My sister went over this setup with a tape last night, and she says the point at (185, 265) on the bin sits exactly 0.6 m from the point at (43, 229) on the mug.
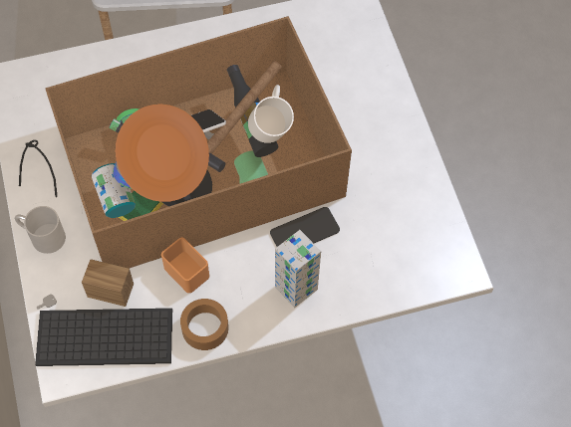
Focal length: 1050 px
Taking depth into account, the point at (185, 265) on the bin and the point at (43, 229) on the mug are 0.6 m apart.
